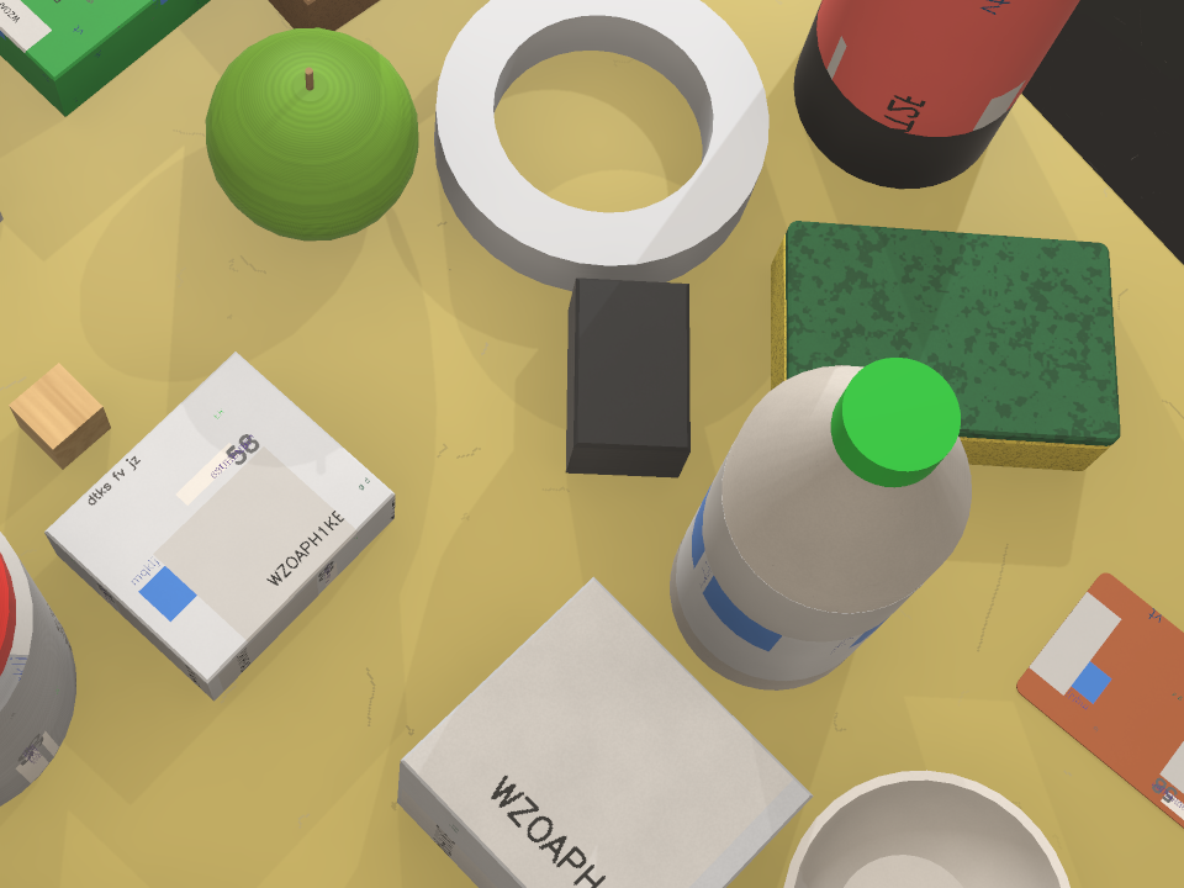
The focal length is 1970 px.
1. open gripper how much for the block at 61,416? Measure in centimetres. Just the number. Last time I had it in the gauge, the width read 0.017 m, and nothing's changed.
1.7
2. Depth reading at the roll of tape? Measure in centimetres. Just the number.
49.4
